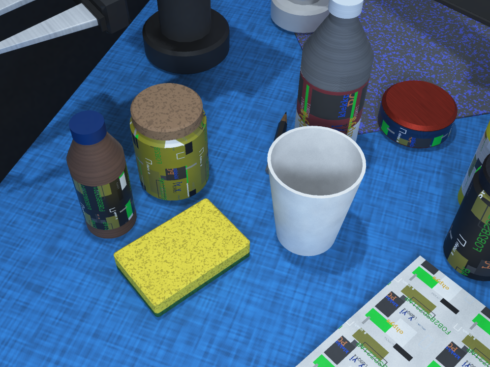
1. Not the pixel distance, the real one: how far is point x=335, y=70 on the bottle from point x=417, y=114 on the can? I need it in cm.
16.3cm
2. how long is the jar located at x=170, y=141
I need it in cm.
12cm
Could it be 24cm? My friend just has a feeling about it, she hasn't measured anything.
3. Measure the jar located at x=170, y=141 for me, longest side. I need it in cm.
12cm
